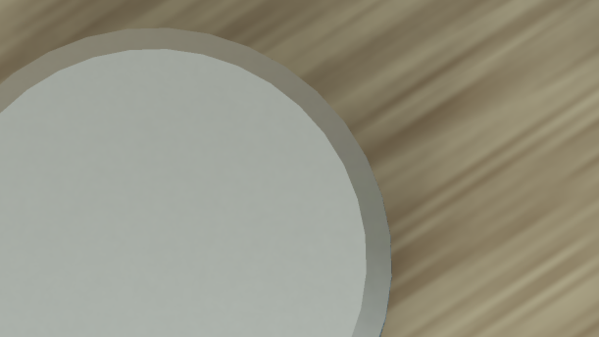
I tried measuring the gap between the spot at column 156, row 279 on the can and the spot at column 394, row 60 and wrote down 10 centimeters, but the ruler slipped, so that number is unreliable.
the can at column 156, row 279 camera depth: 73 centimeters.
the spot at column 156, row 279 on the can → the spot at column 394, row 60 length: 13 centimeters.
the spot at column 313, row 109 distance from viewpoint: 73 centimeters.
